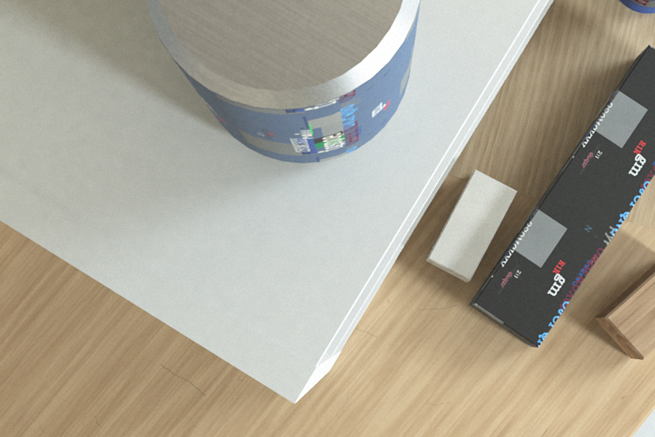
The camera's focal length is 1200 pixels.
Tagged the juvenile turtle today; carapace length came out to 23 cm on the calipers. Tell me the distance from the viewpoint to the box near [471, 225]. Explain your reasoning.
Actual size ~ 2.9 cm
Edge pixels: (450, 214), (492, 237)
Size in pixels = sqrt((492 - 450)**2 + (237 - 214)**2) = 48 px
Distance = focal length * actual size / size in pixels = 1200 * 2.9 / 48 = 72.5 cm
